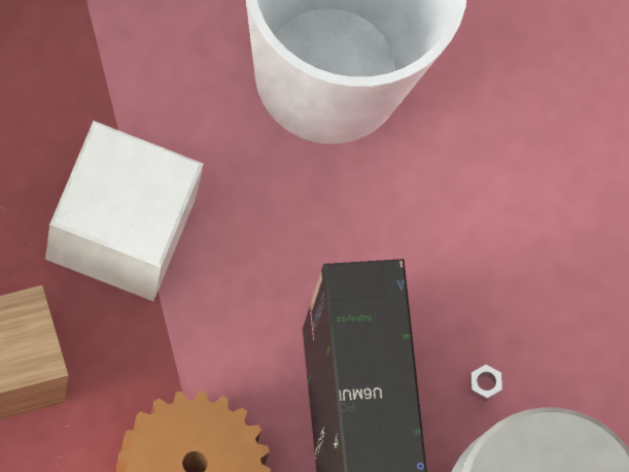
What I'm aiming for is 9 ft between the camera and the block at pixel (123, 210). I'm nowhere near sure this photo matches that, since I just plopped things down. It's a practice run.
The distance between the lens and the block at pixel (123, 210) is 4 ft.
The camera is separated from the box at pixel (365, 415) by 4 ft.
